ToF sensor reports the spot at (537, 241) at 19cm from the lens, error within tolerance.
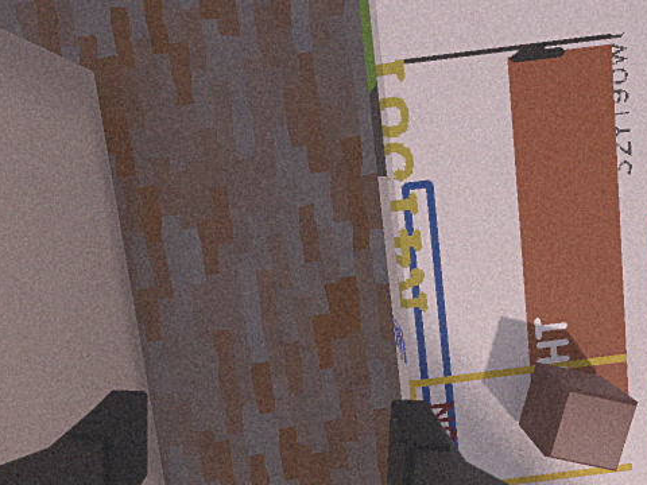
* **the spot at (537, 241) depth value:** 19cm
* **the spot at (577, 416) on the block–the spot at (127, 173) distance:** 85.6cm
